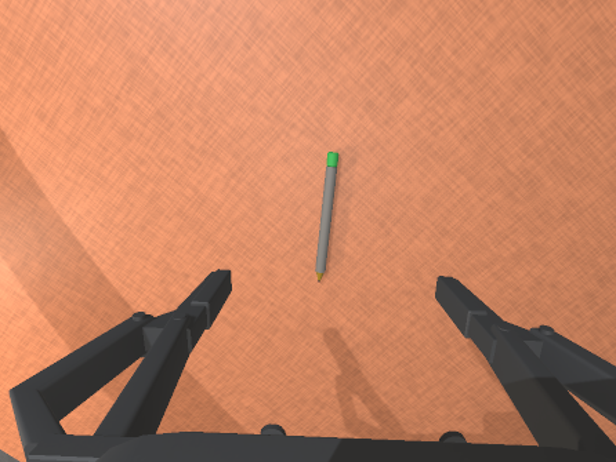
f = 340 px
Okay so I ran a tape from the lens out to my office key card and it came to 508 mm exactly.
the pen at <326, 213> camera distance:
286 mm
